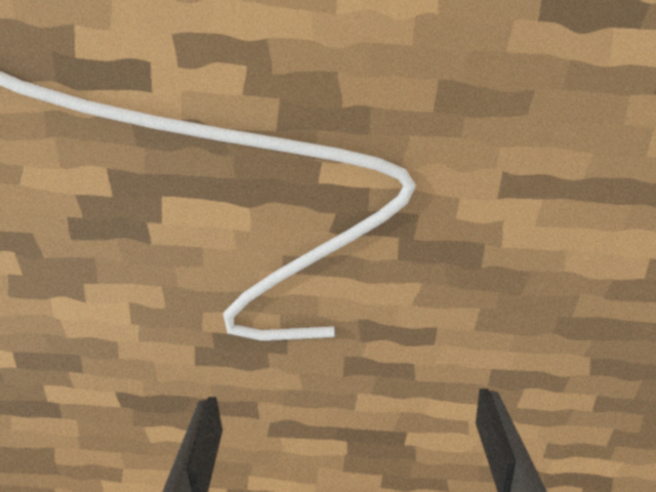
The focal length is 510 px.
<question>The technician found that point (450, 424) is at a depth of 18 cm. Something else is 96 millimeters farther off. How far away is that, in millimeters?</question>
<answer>276 millimeters</answer>
